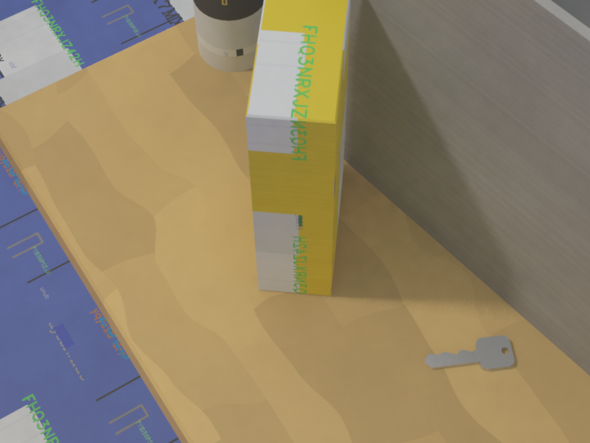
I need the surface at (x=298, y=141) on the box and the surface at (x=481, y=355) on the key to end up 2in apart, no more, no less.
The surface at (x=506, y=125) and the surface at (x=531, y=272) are 4in apart.
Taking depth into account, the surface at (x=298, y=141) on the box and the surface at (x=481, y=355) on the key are 7in apart.
